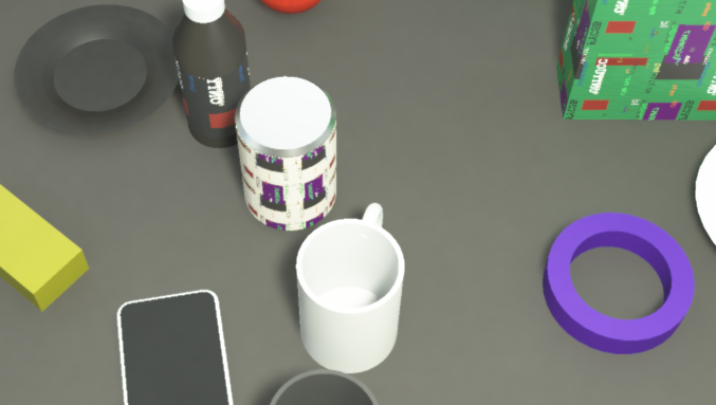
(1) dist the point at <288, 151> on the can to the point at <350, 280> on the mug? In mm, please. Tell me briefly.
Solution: Around 117 millimetres, point to point.
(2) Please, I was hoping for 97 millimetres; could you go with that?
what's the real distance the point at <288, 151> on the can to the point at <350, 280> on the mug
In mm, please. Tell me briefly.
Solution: roughly 117 millimetres
